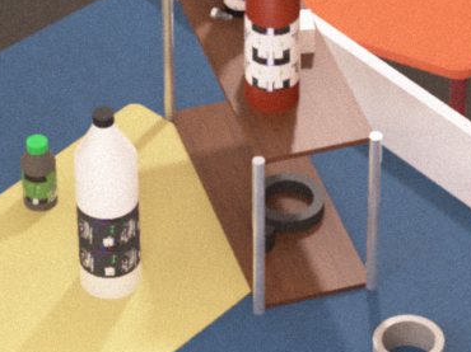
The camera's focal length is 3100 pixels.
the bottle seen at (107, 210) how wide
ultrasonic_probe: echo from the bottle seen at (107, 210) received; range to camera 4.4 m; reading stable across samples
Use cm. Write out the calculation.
Depth ≈ 440.0 cm, as given
Opposite edges: (77, 203), (138, 200)
Size in pixels = sqrt((138 - 77)^2 + (203 - 200)^2) = 61 px
Actual size = depth * size in pixels / focal length = 440.0 * 61 / 3100 = 8.7 cm
